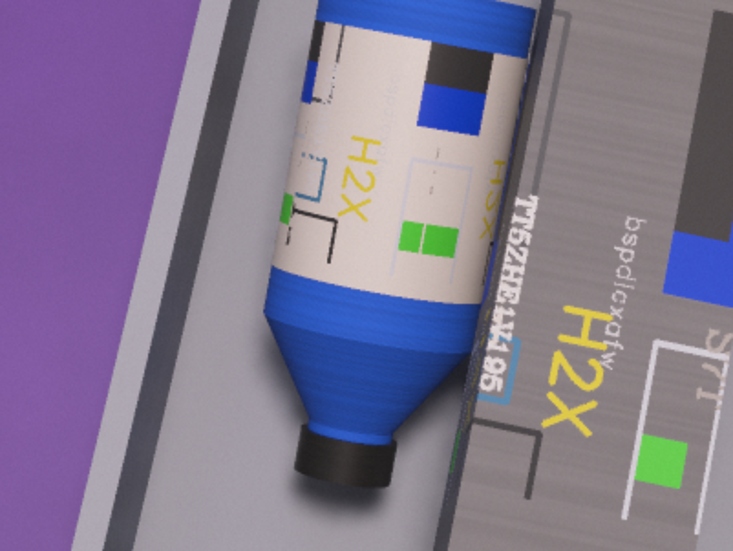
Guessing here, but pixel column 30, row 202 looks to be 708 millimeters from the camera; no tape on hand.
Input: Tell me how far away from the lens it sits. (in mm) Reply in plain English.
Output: The distance between the lens and pixel column 30, row 202 is 842 millimeters.
